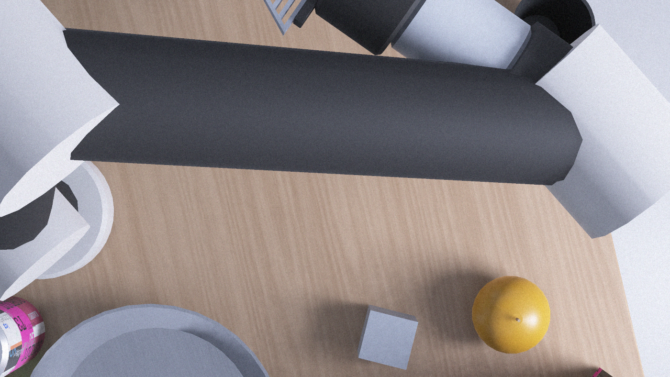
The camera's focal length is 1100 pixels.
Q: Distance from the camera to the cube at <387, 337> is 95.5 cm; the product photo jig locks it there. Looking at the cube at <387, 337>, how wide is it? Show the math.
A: Depth ≈ 95.5 cm (given)
Edges: (362, 330), (412, 343)
Apparent size = √((412 − 362)² + (343 − 330)²) = 52 px
Actual size = depth × apparent size ÷ focal length = 95.5 × 52 ÷ 1100 = 4.5 cm
